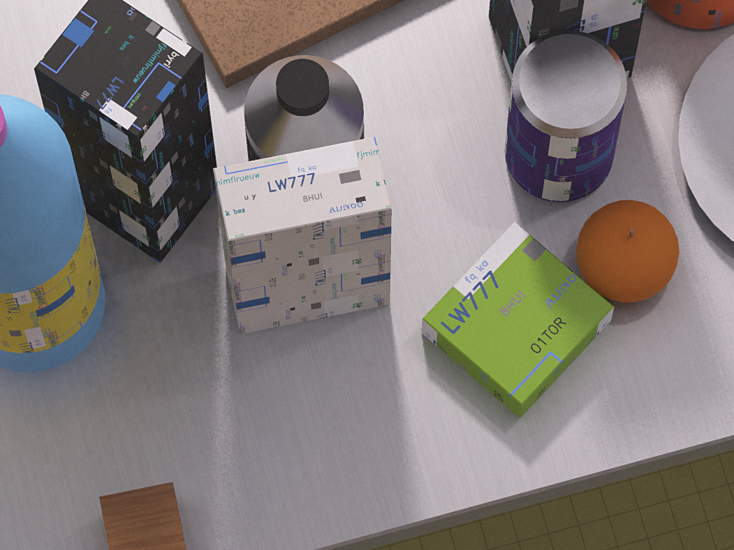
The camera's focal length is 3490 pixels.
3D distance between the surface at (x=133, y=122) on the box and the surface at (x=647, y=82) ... 1.3 feet
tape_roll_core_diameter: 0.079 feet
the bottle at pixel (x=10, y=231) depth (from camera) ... 6 feet
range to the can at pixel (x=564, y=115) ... 6.5 feet
